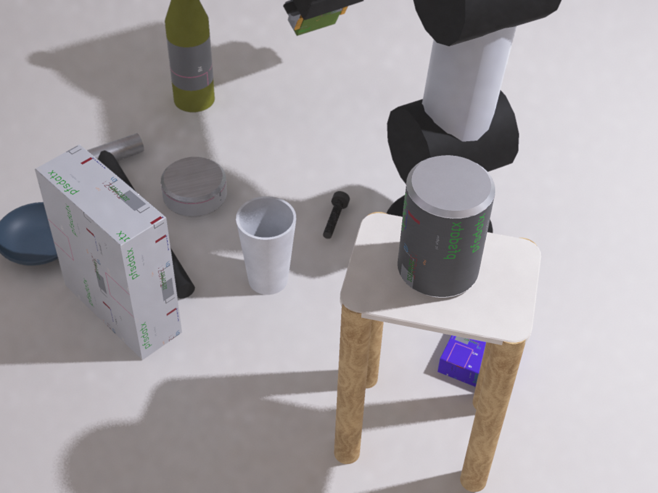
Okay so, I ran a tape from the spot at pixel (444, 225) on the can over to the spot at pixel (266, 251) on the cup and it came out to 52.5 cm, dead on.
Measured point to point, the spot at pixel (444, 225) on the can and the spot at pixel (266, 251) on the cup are 52.5 cm apart.
